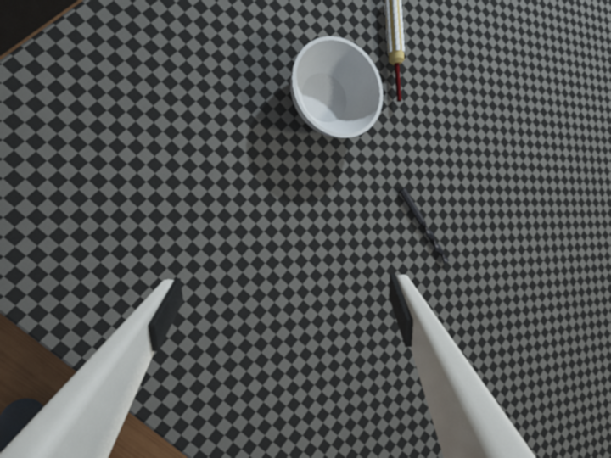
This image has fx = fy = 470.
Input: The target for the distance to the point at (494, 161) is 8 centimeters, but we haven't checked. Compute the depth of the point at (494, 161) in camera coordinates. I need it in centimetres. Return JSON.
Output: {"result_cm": 51.1}
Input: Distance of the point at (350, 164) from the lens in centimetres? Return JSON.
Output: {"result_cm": 43.5}
